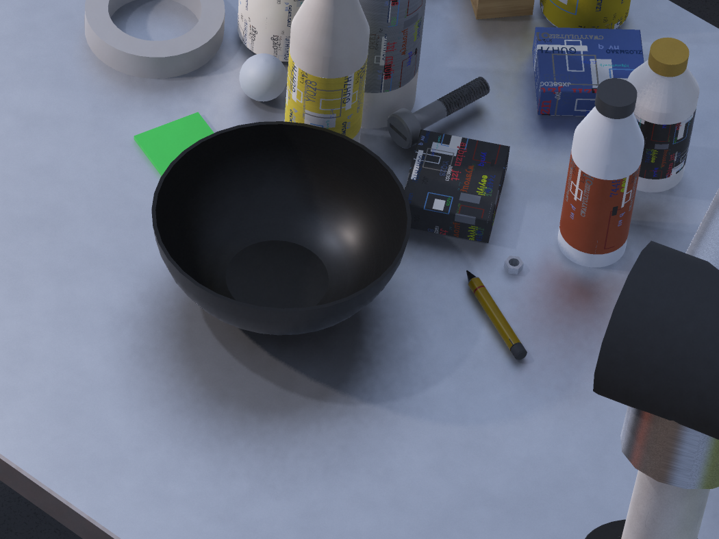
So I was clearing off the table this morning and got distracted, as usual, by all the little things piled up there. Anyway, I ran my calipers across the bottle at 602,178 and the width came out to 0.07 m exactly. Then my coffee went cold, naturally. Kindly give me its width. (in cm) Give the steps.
Physical size ≈ 7.0 cm (given)
There's nothing to calculate: the width is 7.0 cm.
